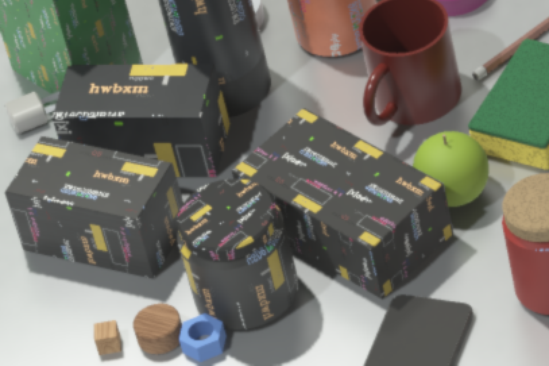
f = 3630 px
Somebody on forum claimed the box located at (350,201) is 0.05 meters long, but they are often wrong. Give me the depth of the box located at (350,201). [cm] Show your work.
True size: about 16.7 cm
Edge pixels: (256, 151), (431, 252)
Size in pixels = sqrt((431 - 256)^2 + (252 - 151)^2) = 202 px
Distance = focal length * true size / size in pixels = 3630 * 16.7 / 202 = 300.1 cm
